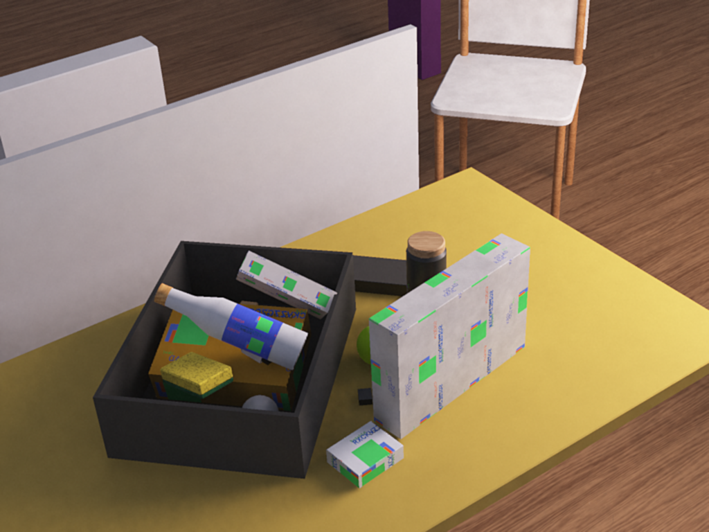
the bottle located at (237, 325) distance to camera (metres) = 1.6
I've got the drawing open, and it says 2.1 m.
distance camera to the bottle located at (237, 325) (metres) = 2.1
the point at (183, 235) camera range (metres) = 2.8
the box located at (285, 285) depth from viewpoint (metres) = 2.2
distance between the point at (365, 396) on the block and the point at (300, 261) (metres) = 0.4
